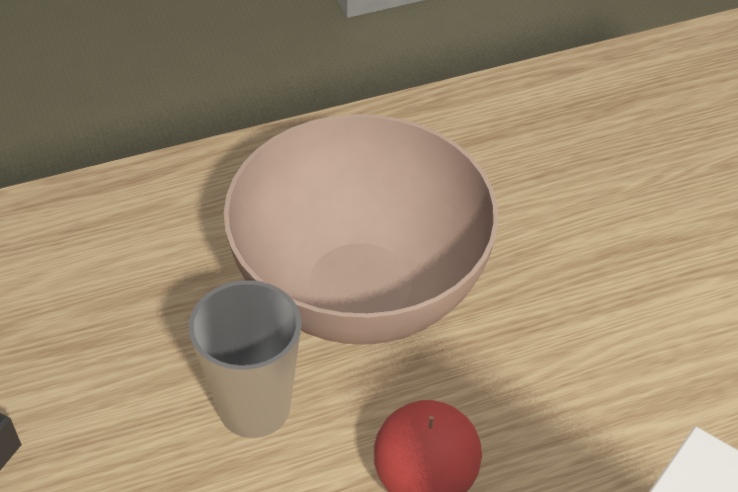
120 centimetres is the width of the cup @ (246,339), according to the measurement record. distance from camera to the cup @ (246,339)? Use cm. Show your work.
120 centimetres can't be right, so I'll go by the picture.
Real size ≈ 5.6 cm
Edge pixels: (199, 359), (296, 359)
Size in pixels = 296 - 199 = 97 px
Focal length ≈ 1200 px
Distance = focal length · real size / size in pixels = 1200 · 5.6 / 97 = 69.3 cm
